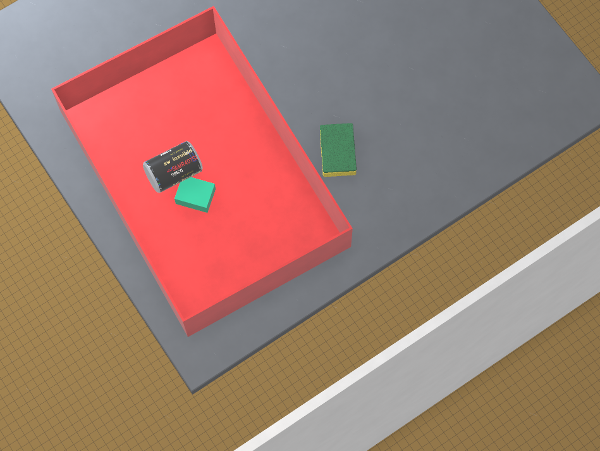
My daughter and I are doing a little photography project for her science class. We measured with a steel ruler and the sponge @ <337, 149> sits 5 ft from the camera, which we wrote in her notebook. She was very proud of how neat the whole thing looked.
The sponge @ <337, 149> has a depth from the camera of 5 ft.
